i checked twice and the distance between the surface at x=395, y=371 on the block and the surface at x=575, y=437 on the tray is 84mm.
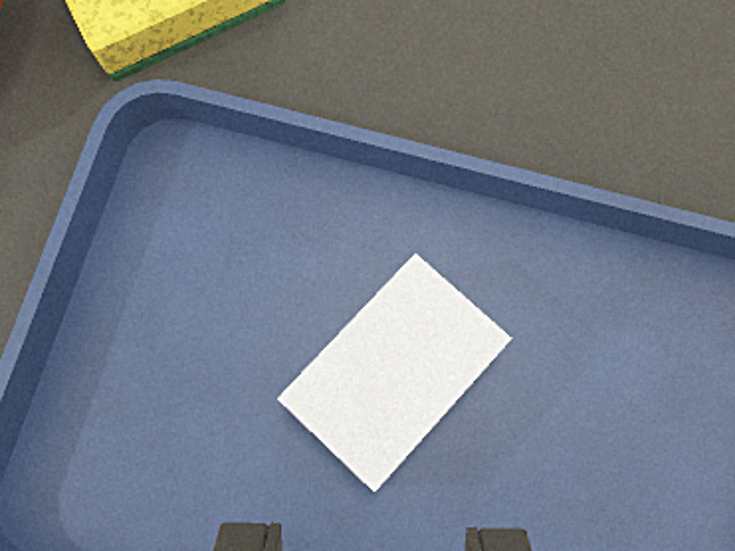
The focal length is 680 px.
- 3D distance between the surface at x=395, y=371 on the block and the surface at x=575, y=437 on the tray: 84mm
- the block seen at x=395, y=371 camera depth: 248mm
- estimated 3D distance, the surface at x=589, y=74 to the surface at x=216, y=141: 173mm
